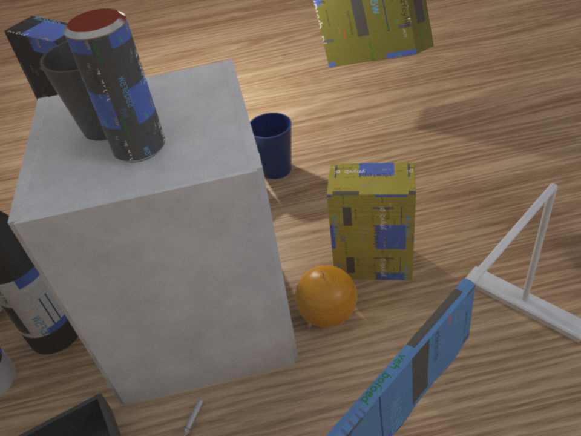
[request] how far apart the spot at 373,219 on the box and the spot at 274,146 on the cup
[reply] 28.3 cm.
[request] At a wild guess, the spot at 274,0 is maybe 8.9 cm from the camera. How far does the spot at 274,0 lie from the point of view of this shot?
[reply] 159.9 cm.
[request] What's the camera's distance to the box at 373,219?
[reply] 74.6 cm.
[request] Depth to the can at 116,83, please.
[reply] 49.5 cm.
